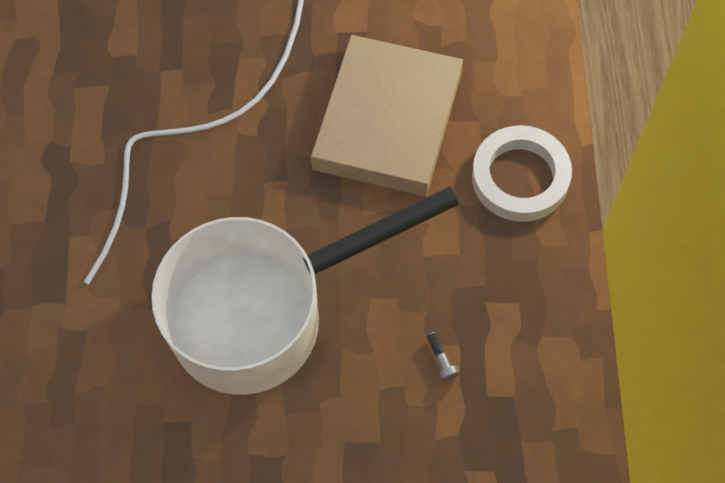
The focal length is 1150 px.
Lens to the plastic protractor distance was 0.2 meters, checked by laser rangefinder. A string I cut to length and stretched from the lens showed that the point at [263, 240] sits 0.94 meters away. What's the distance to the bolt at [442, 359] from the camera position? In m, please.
~0.92 meters.
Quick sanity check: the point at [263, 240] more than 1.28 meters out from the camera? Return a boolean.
False
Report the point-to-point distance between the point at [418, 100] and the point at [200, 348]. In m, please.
~0.28 meters.
